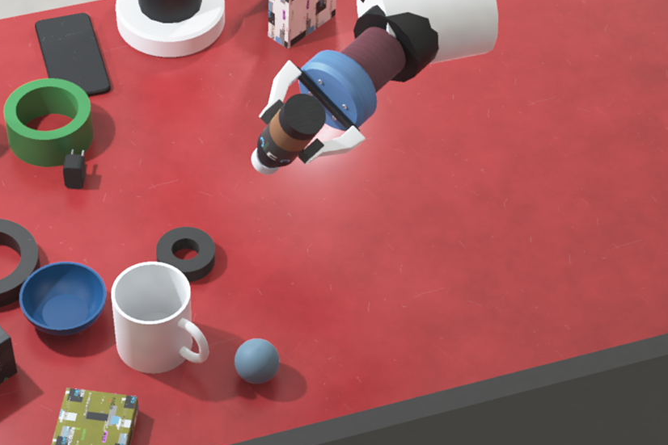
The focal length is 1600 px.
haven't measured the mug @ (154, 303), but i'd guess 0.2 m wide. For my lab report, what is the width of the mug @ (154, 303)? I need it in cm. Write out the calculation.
Depth ≈ 168.7 cm
Edges: (115, 327), (190, 308)
Size in the image = √((190 - 115)² + (327 - 308)²) = 77 px
Real size = depth × size in the image / focal length = 168.7 × 77 / 1600 = 8.1 cm
